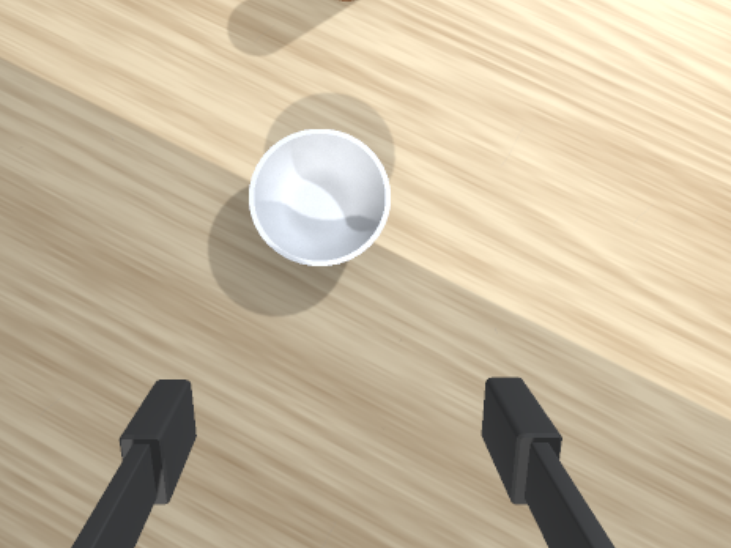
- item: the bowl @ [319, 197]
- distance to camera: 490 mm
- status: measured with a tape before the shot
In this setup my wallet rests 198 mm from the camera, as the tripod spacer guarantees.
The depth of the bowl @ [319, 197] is 490 mm.
